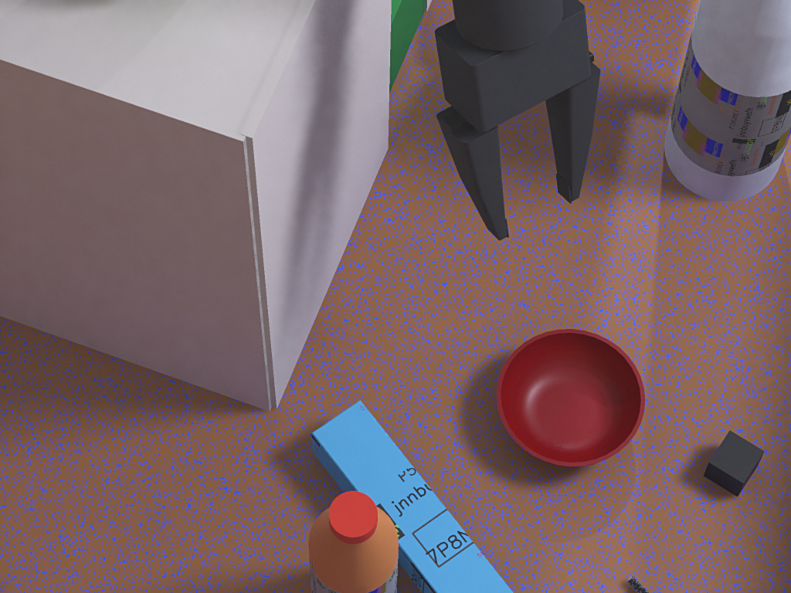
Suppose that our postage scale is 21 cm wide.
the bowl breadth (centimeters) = 10
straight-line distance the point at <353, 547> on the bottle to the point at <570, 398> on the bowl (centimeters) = 27
